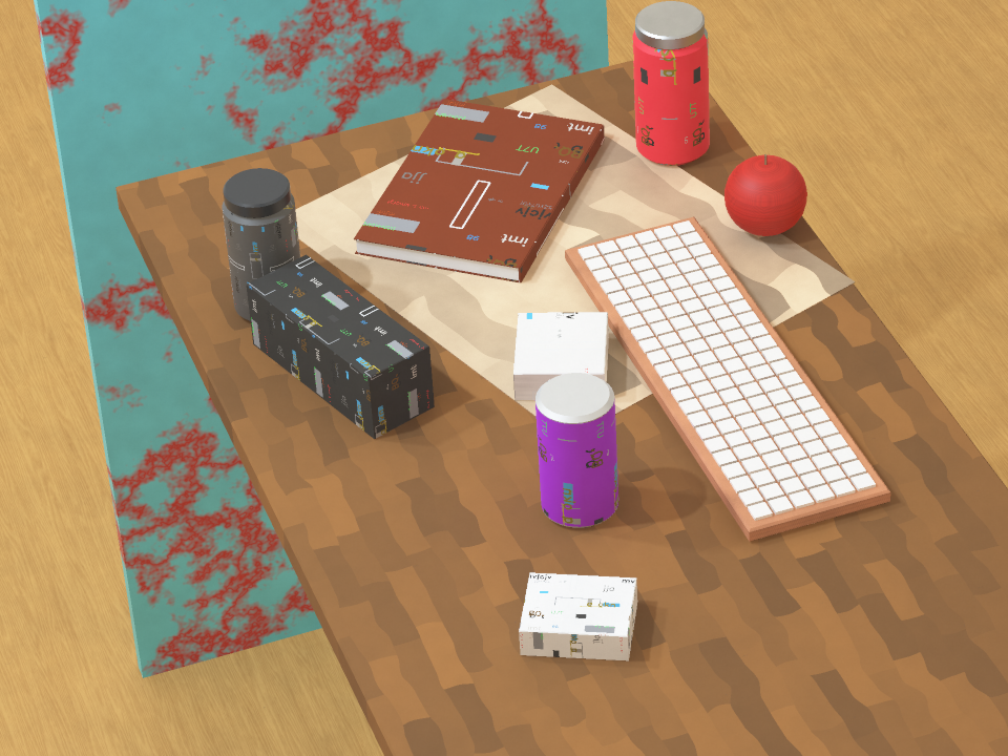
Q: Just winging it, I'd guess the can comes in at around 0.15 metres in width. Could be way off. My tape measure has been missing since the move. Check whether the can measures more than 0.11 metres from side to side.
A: No
